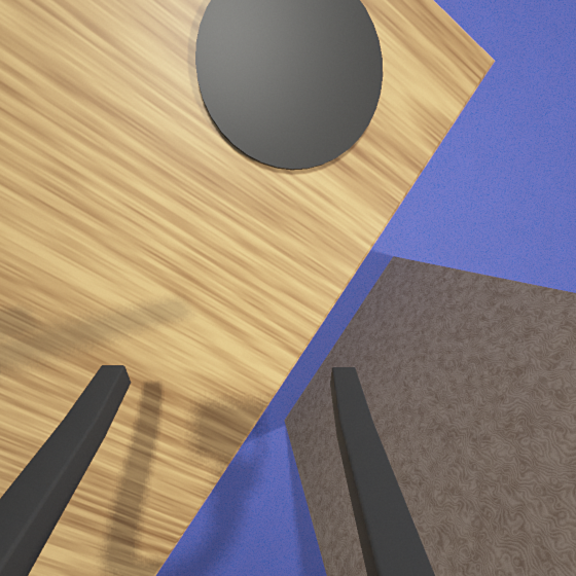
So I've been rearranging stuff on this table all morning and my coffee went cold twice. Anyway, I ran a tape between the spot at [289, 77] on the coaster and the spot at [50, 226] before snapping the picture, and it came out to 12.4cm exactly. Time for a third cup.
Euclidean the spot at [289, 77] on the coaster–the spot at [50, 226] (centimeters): 12.4
